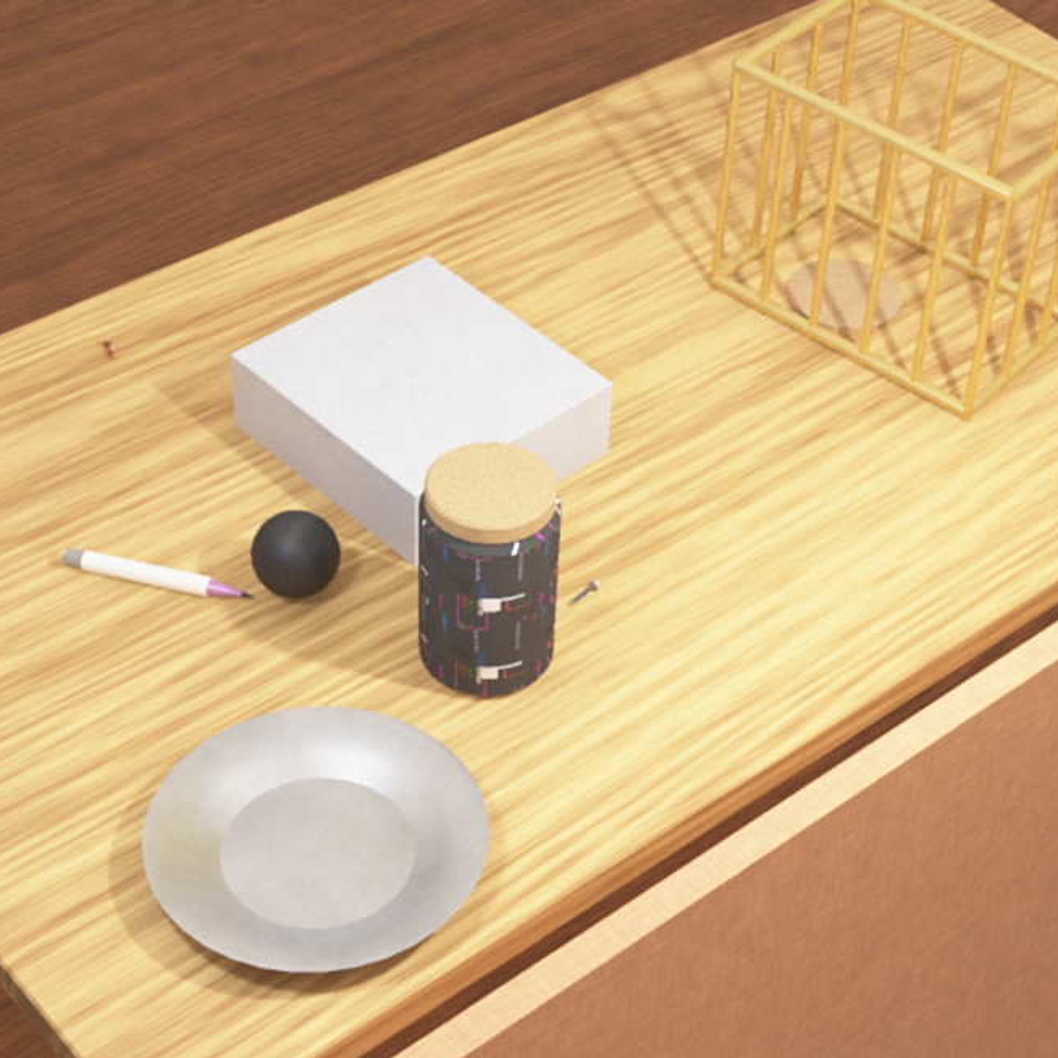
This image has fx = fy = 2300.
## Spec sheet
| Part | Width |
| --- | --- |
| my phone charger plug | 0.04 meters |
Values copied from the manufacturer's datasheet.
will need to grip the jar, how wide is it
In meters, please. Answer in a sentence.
I'd put it at 0.08 meters.
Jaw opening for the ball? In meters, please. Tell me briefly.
Just about 0.06 meters.
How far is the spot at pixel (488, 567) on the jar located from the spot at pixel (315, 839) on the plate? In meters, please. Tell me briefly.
roughly 0.19 meters
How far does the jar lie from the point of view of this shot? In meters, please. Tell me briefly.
Roughly 1.34 meters.
